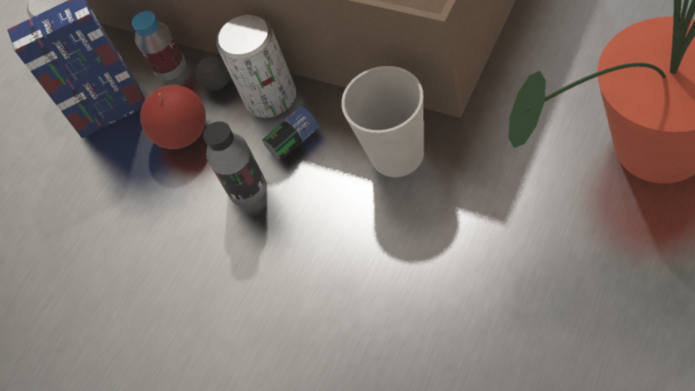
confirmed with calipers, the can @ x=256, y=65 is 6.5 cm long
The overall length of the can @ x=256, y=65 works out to 6.5 cm.
